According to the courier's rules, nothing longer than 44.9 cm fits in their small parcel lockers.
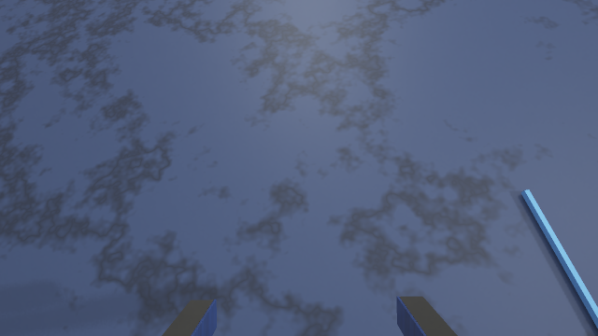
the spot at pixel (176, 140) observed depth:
27.4 cm
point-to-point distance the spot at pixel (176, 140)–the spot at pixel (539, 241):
22.8 cm
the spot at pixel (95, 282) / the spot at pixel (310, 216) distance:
12.7 cm
